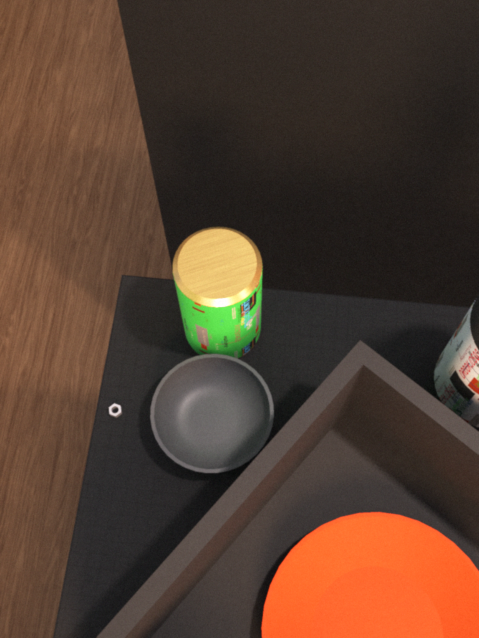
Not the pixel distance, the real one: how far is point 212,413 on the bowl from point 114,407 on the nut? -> The 3D distance between point 212,413 on the bowl and point 114,407 on the nut comes to 3.2 inches.
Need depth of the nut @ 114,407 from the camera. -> The camera is separated from the nut @ 114,407 by 25.6 inches.
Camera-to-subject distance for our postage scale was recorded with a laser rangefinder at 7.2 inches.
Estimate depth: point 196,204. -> Point 196,204 is at a depth of 35.9 inches.
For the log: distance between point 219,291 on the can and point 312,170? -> The 3D distance between point 219,291 on the can and point 312,170 comes to 12.2 inches.
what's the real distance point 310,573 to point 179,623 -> In the real scene, point 310,573 and point 179,623 are separated by 4.1 inches, point to point.
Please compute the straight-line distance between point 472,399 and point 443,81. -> A straight line from point 472,399 to point 443,81 would be 11.4 inches long.
